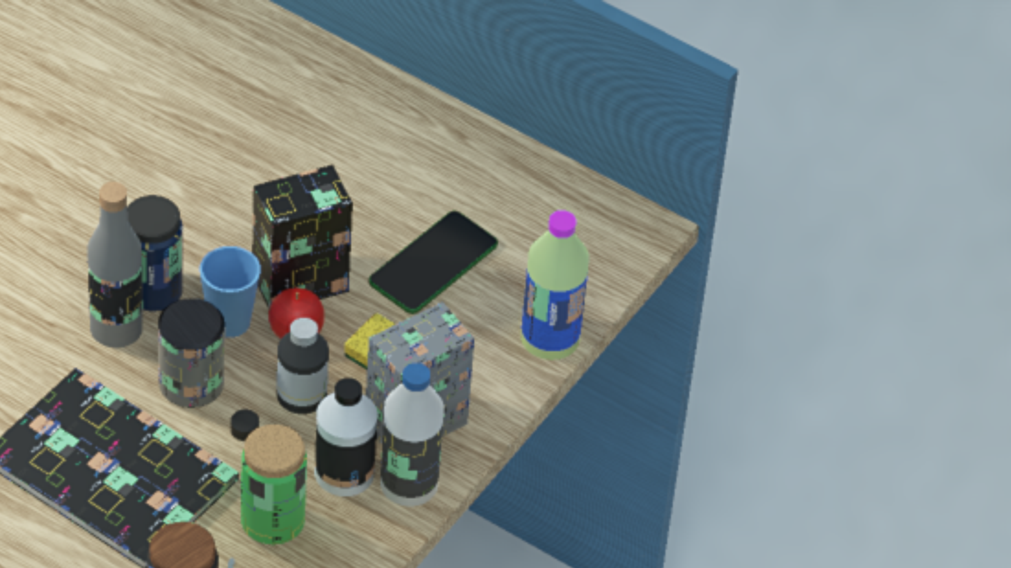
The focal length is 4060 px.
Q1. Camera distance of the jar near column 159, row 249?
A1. 4.54 m

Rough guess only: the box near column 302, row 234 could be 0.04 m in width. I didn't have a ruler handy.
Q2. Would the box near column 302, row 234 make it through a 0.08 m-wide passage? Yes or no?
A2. No

